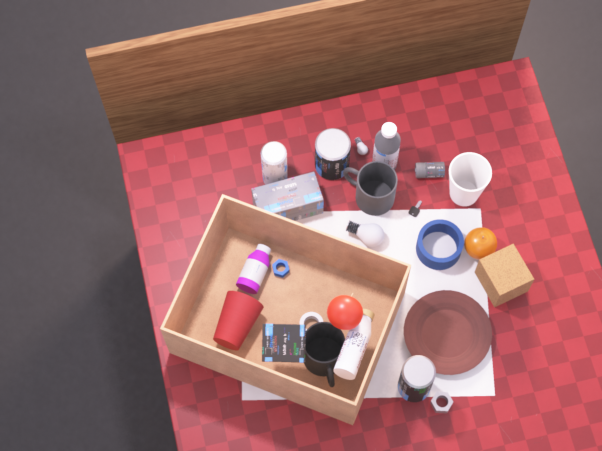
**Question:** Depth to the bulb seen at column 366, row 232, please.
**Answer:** 2.55m.

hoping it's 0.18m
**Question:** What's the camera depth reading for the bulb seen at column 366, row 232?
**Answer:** 2.55m.

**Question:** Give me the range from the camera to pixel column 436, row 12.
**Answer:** 2.63m.

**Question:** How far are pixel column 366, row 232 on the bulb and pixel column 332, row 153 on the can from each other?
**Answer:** 0.18m.

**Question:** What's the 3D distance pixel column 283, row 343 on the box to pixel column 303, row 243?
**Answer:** 0.24m.

